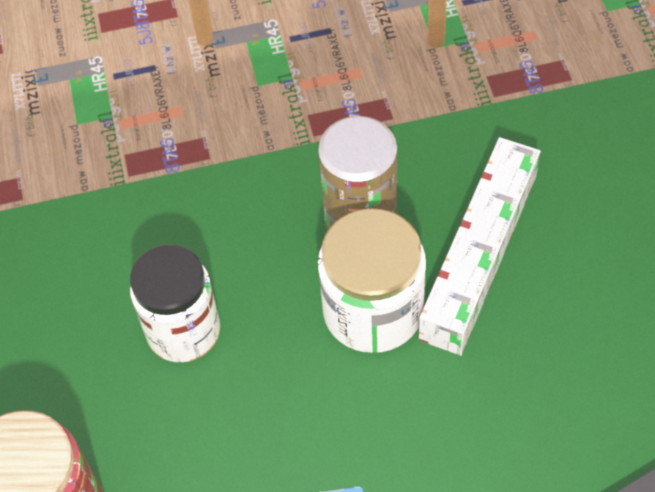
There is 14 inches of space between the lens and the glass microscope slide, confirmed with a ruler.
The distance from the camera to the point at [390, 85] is 83 inches.
